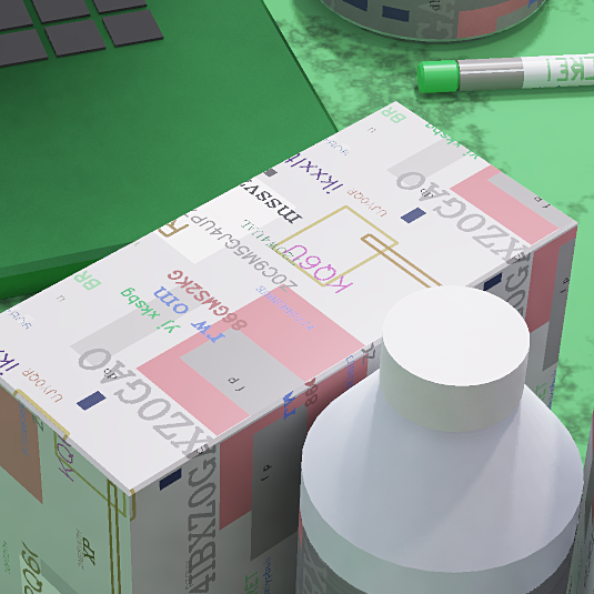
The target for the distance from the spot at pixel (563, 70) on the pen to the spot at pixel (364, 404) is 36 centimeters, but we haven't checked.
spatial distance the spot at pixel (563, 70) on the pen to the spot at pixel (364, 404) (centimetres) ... 28.2
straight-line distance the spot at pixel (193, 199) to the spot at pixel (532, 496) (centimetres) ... 22.7
